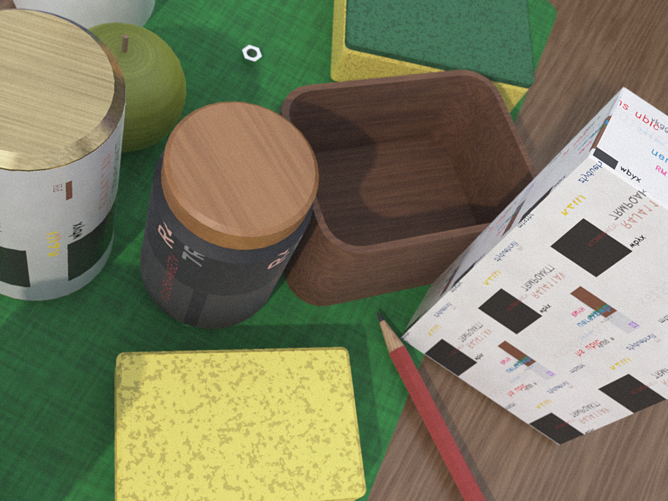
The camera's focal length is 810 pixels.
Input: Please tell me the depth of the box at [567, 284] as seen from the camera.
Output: 309 millimetres
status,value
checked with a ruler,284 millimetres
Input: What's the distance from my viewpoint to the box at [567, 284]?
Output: 284 millimetres
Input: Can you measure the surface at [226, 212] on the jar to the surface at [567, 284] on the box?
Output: 120 millimetres
